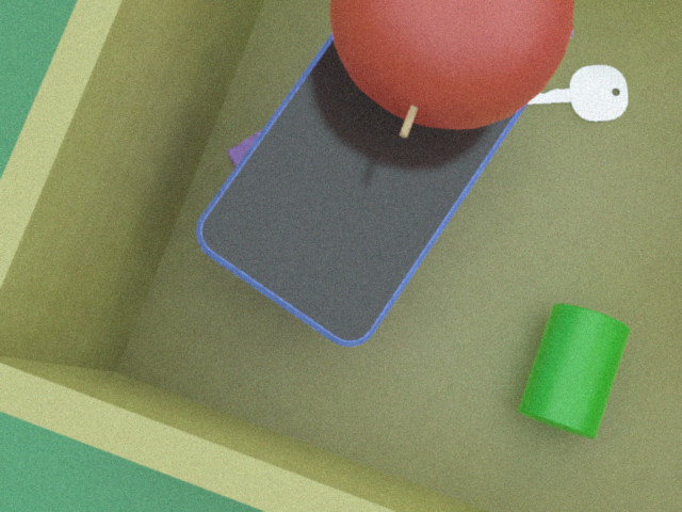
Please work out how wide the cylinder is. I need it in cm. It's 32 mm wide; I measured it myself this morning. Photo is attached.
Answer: 3.2 centimetres.
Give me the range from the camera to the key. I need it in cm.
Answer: About 43.5 centimetres.
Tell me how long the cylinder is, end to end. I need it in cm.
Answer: About 4.9 centimetres.
